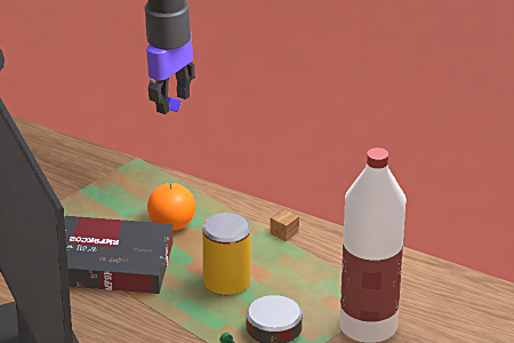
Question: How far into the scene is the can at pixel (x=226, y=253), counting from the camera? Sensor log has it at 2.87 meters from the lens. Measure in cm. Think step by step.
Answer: Depth = 287.0 cm (from the question)
Answer: 287.0 cm
